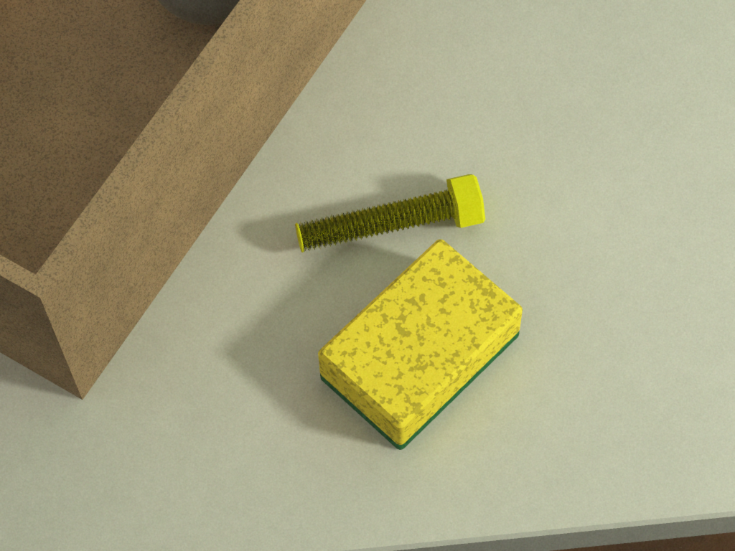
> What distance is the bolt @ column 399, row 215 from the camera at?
Roughly 93.9 cm.
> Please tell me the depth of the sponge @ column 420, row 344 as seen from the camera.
Estimated at 89.4 cm.
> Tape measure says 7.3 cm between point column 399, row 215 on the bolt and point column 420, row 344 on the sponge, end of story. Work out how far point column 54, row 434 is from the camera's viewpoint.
The camera is 85.4 cm from point column 54, row 434.
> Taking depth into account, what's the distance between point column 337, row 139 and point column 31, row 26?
Straight line: 16.8 cm.
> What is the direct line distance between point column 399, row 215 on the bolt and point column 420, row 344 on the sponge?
Straight line: 7.3 cm.
